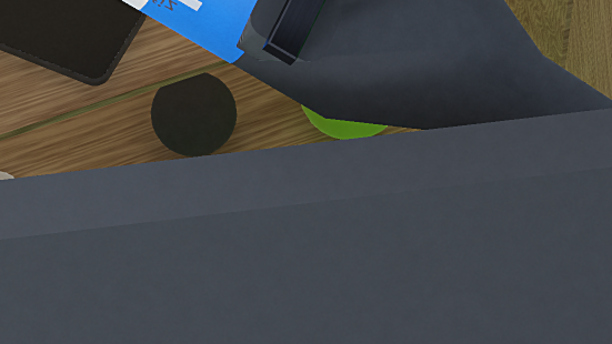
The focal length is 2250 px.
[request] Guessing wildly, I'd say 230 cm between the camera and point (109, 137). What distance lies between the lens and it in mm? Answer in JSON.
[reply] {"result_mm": 1776}
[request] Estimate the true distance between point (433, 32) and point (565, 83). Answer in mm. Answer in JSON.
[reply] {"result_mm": 56}
